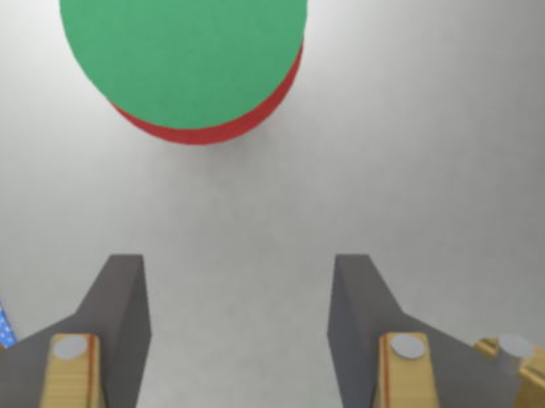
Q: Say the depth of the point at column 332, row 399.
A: about 24.5 cm
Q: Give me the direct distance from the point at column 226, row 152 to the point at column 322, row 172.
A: about 4.2 cm
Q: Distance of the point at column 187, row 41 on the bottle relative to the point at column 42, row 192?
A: about 16.7 cm
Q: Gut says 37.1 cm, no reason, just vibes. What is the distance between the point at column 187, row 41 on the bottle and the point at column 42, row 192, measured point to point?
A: about 16.7 cm
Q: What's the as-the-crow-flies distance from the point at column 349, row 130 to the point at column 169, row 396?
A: about 14.9 cm
